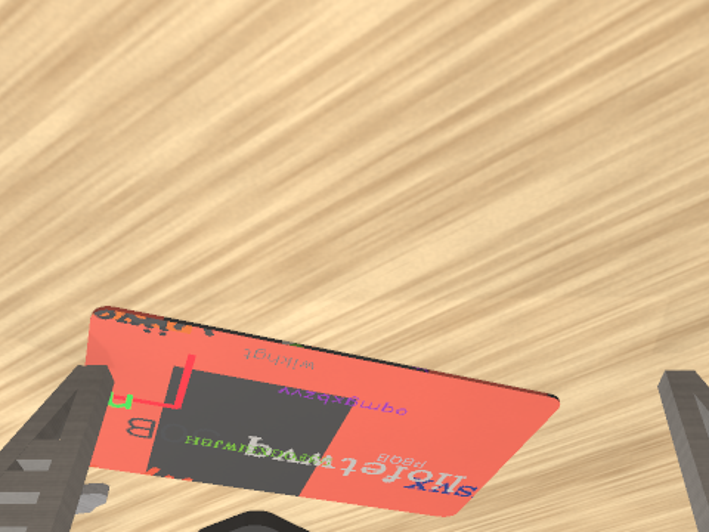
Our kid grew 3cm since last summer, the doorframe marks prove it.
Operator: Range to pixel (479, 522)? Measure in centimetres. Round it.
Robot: 18cm
